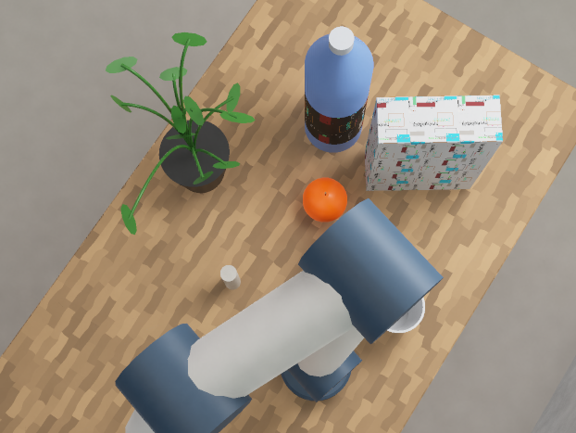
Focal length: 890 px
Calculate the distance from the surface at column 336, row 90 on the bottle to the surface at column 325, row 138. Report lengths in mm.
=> 181 millimeters
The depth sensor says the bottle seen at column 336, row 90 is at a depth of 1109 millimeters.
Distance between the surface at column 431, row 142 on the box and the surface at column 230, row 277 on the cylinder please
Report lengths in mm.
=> 335 millimeters
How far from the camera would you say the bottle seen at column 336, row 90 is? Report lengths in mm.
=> 1109 millimeters
